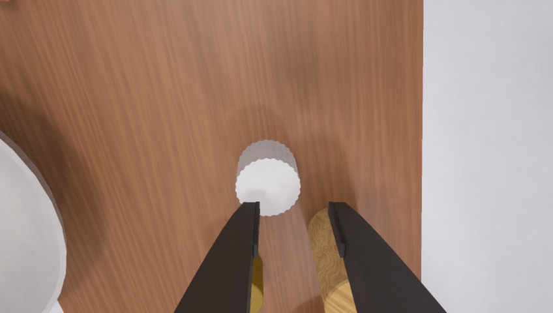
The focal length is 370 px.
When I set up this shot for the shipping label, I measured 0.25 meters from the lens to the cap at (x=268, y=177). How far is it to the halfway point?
0.125 meters
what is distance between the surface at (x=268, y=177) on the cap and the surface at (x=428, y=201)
0.146 meters
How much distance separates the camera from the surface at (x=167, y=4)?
0.238 meters
